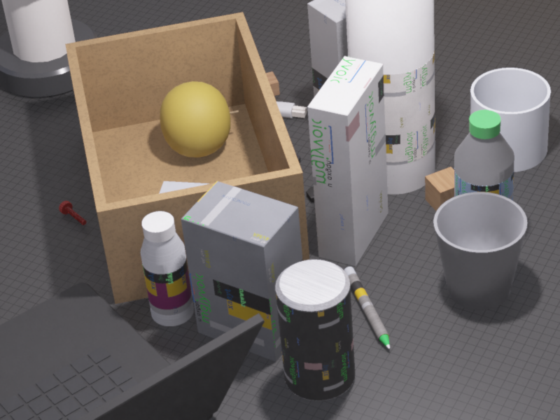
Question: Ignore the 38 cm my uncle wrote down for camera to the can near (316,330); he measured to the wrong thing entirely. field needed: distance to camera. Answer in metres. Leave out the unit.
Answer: 1.3

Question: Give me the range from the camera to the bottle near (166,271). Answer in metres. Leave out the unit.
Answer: 1.4

